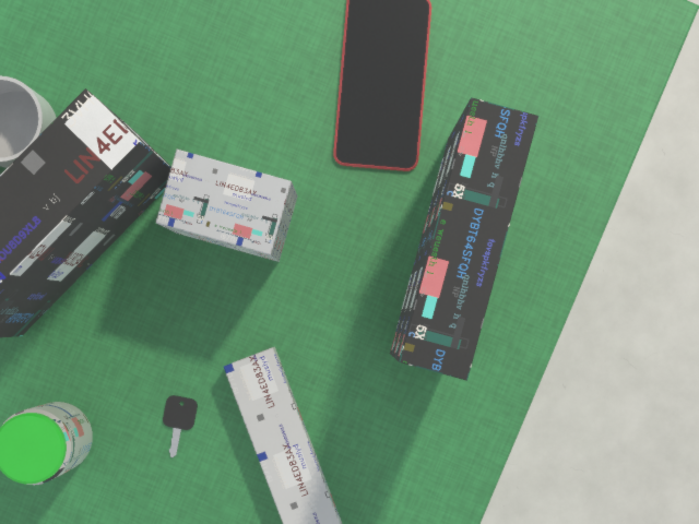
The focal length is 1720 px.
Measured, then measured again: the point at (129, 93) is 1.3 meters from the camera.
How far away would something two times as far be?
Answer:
2.6 meters
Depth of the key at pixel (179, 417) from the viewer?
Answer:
~1.29 meters
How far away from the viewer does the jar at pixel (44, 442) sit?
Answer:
~1.17 meters
